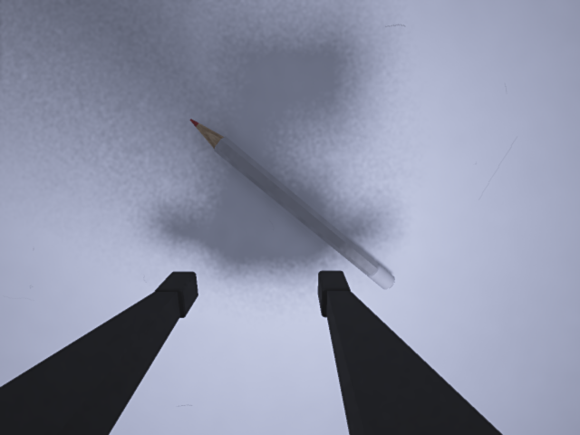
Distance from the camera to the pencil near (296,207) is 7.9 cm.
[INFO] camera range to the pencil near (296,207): 7.9 cm
